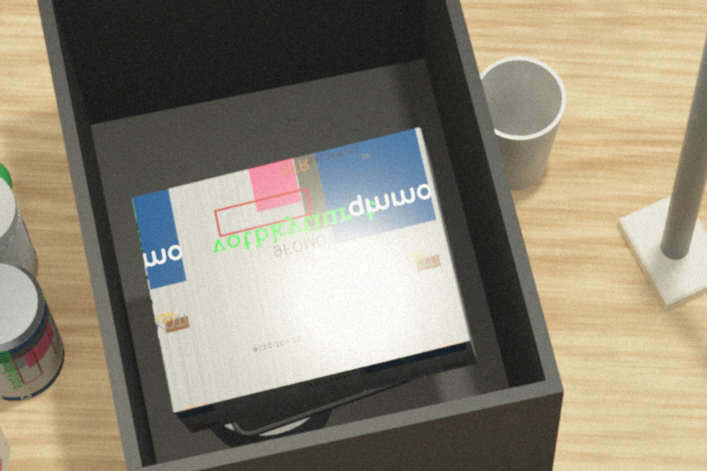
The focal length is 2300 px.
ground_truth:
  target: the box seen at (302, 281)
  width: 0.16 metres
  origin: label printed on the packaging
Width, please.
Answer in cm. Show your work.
Actual size: about 16.0 cm (as stated)
There's nothing to calculate: the width is 16.0 cm.
